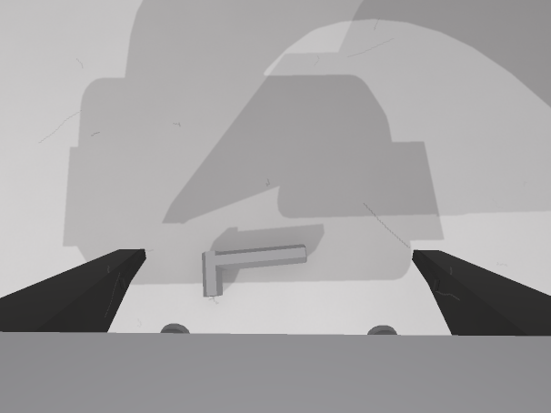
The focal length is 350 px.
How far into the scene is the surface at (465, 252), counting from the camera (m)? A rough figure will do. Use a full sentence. The camera depth at the surface at (465, 252) is 0.13 m.
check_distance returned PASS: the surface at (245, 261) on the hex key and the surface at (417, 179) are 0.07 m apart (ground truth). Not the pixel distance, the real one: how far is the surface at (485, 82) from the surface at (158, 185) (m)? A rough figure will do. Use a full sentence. The vector from the surface at (485, 82) to the surface at (158, 185) has a length of 0.14 m.
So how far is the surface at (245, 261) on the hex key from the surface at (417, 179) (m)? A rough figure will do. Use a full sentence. The surface at (245, 261) on the hex key and the surface at (417, 179) are 0.07 m apart.
